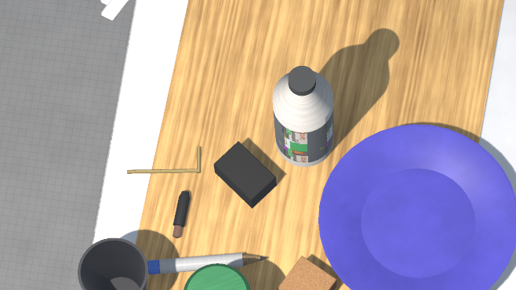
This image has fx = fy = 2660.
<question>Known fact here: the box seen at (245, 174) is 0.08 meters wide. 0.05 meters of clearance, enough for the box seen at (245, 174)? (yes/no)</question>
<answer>No</answer>
